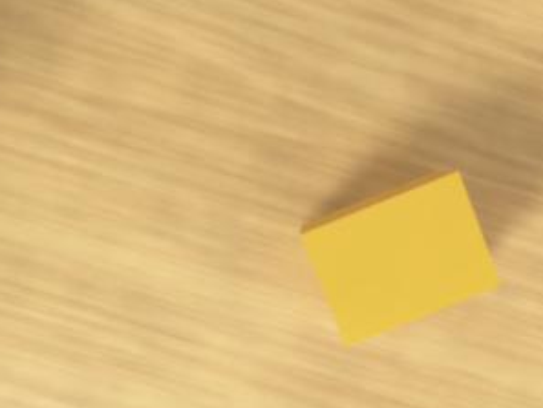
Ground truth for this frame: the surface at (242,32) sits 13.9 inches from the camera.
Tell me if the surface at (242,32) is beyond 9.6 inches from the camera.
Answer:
Yep
